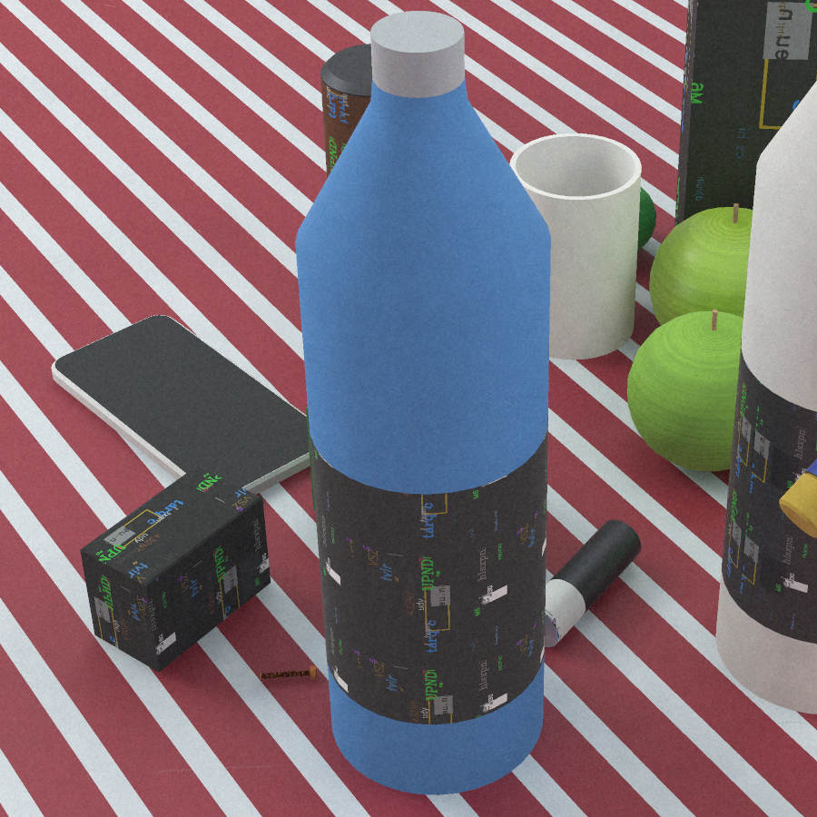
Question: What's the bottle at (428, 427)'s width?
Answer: About 0.085 m across.

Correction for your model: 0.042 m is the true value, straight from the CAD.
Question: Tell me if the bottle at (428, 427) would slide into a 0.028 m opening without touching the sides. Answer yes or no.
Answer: no

